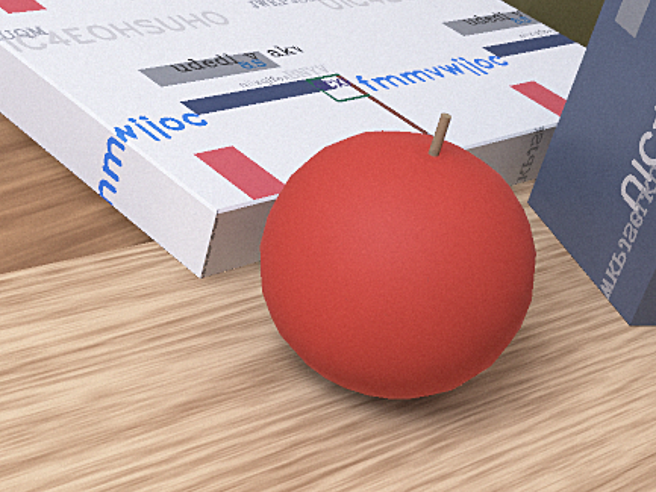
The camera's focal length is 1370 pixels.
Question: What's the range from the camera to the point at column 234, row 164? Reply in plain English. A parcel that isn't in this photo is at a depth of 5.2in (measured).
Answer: The z-distance from the camera to the point at column 234, row 164 is 14.7in.

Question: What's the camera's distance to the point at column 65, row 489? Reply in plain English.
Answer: The distance from the camera to the point at column 65, row 489 is 11in.

